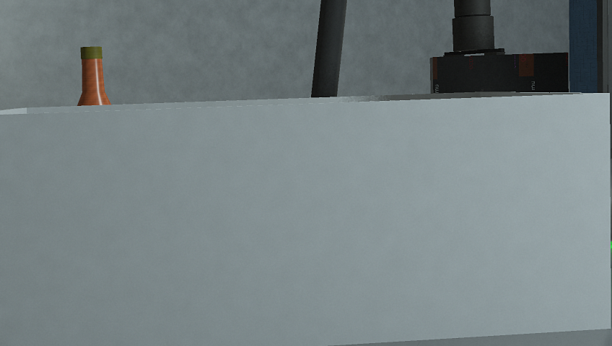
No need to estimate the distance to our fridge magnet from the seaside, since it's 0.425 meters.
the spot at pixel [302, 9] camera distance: 4.243 meters.
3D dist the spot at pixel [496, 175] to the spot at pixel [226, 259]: 0.257 meters.
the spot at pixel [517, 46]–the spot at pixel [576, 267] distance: 4.168 meters.
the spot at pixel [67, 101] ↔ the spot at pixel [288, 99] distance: 2.634 meters.
